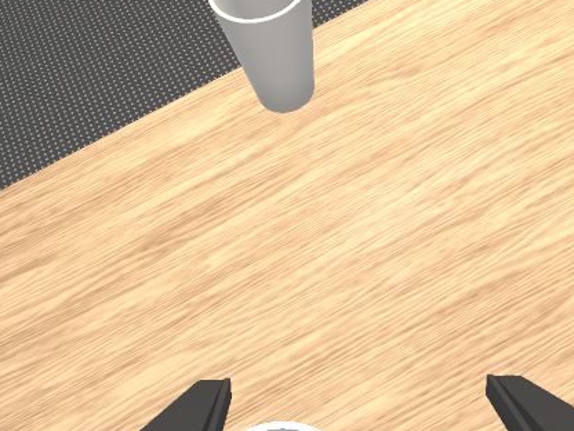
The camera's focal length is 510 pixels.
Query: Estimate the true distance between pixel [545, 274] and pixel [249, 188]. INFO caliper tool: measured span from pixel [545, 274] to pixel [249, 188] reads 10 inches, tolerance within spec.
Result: 10 inches
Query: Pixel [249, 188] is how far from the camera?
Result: ~18.2 inches
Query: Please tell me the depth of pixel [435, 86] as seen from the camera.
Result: ~18.7 inches
